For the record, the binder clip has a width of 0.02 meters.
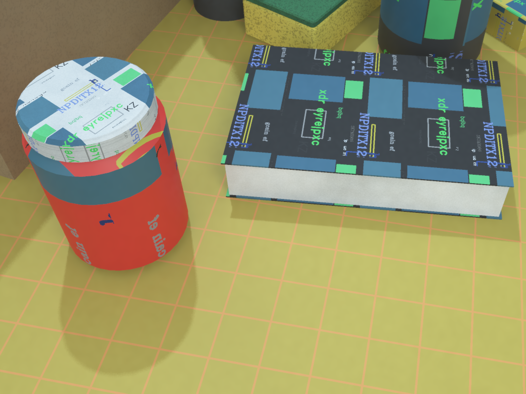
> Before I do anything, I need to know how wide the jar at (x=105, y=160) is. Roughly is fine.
0.07 meters.
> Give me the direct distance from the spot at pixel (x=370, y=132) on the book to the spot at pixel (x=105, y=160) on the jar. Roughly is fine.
0.17 meters.
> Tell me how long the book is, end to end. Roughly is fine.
0.18 meters.
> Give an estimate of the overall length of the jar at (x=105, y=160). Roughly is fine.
0.12 meters.
